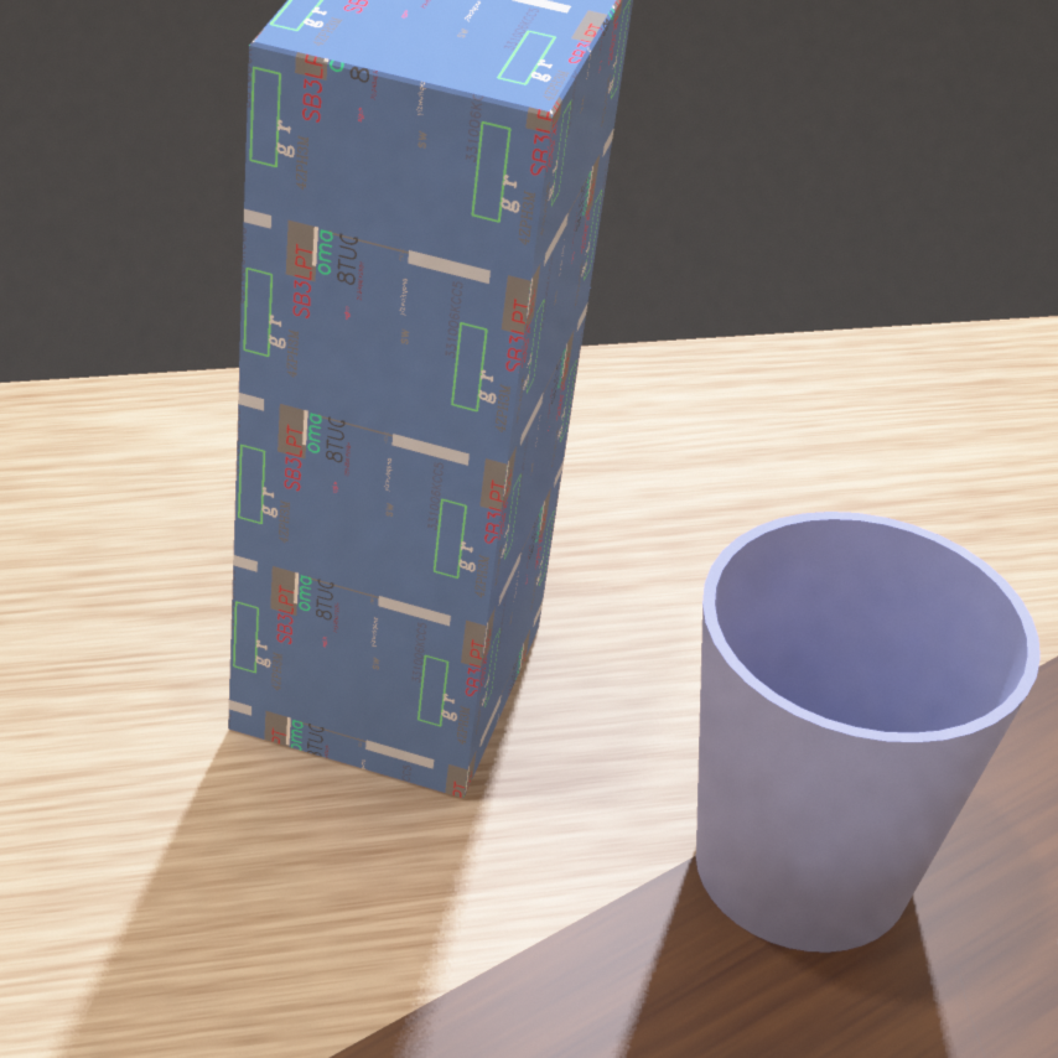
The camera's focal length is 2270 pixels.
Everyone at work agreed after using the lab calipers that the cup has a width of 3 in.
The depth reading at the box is 21.5 in.
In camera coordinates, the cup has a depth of 24.2 in.
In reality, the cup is 3 in wide.
